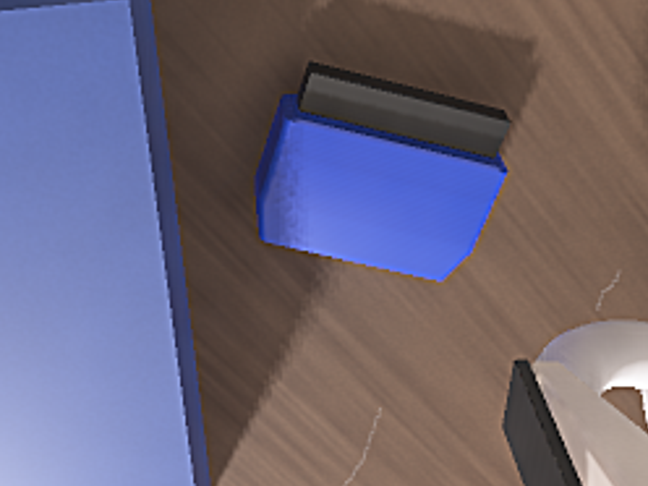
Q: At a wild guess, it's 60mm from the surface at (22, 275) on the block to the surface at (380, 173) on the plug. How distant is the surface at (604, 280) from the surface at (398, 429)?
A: 44mm
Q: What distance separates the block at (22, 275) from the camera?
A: 148mm
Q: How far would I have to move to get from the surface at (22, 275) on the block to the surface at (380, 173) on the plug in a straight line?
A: 56mm
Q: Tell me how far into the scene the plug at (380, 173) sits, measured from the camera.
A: 177mm
